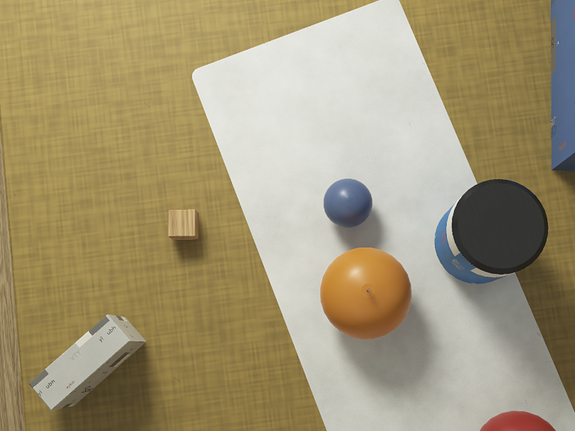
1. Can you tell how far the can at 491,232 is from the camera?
67.3cm
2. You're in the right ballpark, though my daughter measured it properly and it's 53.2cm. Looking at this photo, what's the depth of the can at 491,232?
53.2cm
